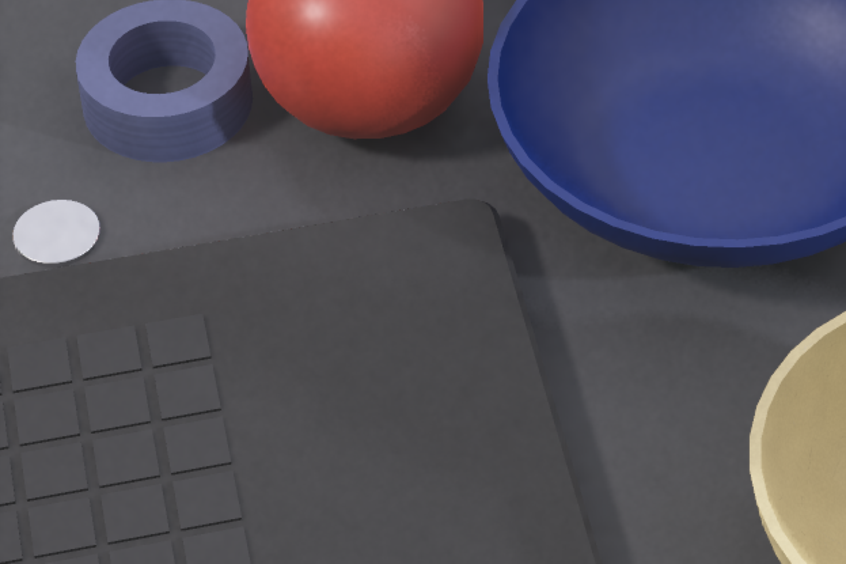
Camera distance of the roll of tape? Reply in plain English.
Looks like 0.871 metres.
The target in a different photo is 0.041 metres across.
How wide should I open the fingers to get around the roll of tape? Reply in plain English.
Close to 0.05 metres.
